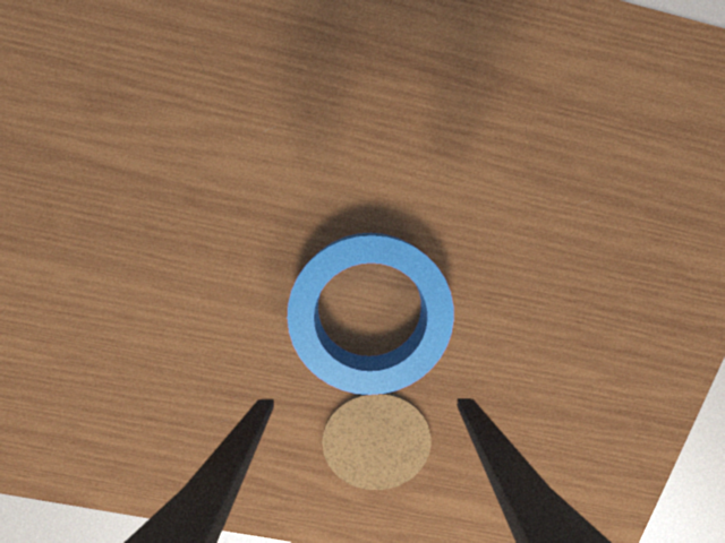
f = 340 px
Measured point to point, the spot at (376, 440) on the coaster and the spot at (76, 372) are 9.3 in apart.
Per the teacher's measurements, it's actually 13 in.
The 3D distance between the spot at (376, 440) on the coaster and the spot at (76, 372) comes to 13 in.
